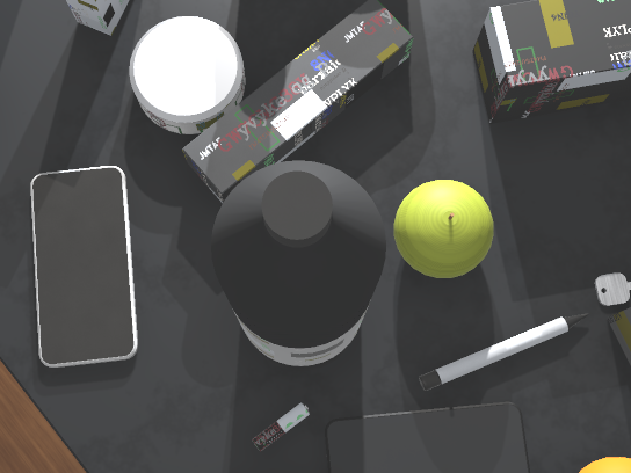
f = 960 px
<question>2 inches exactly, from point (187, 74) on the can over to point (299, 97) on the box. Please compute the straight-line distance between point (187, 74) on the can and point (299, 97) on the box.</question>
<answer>2 inches</answer>
